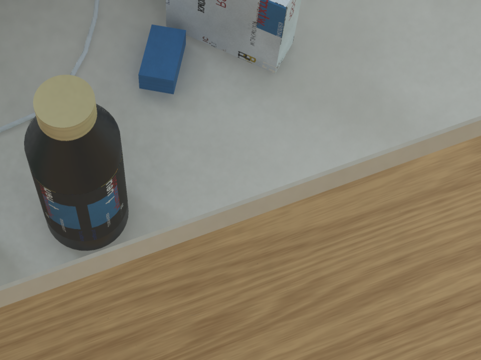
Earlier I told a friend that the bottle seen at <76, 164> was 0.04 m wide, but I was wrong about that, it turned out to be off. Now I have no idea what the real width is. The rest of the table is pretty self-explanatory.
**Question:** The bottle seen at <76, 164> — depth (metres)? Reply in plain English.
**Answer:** The z-distance from the camera to the bottle seen at <76, 164> is 0.466 m.

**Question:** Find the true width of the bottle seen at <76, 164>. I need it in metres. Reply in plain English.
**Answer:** Width-wise, the bottle seen at <76, 164> comes in at 0.048 m.

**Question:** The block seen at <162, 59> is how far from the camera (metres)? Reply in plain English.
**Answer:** The block seen at <162, 59> has a depth from the camera of 0.595 m.

